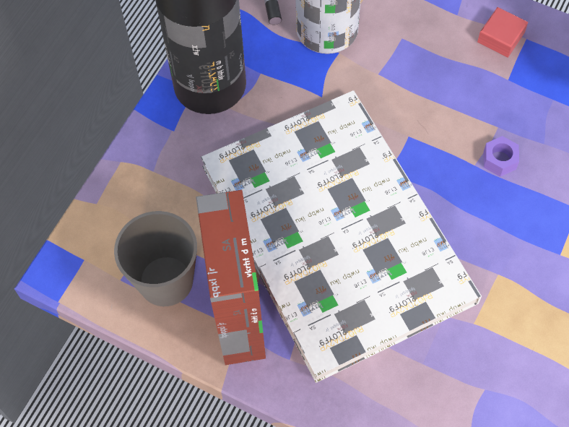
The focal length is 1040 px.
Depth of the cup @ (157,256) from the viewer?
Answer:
About 99.2cm.
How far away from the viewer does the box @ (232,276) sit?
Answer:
About 80.6cm.
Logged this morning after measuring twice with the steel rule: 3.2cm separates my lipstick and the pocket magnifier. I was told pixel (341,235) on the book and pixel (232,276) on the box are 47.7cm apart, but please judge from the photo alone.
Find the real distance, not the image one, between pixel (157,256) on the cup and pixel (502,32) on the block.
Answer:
About 42.6cm.
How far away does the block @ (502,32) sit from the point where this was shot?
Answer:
About 108.1cm.
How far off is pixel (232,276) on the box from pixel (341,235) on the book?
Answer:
About 20.3cm.
